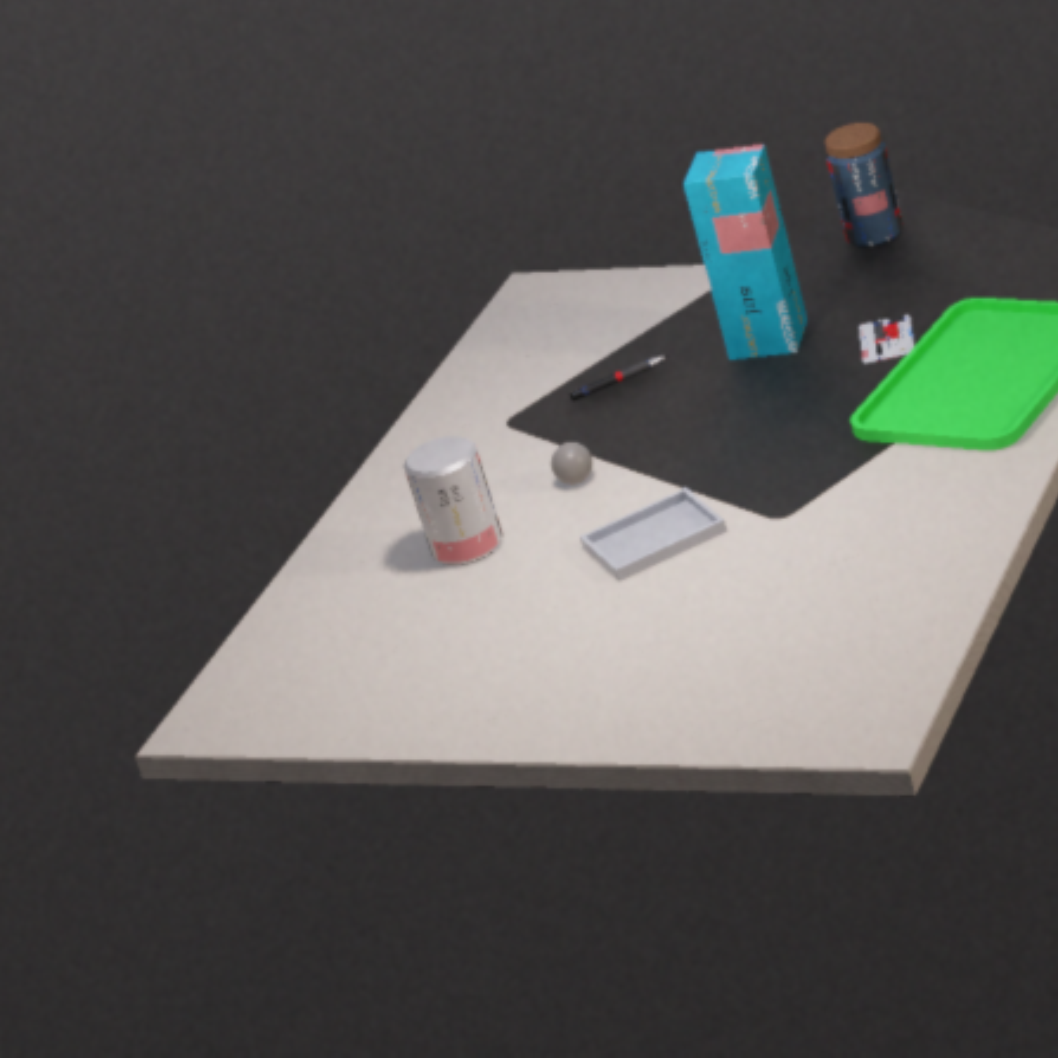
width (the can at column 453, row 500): 7 centimetres
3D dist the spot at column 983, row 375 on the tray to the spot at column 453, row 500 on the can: 56 centimetres
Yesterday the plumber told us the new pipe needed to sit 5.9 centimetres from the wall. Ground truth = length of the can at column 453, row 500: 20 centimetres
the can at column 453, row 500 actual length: 20 centimetres
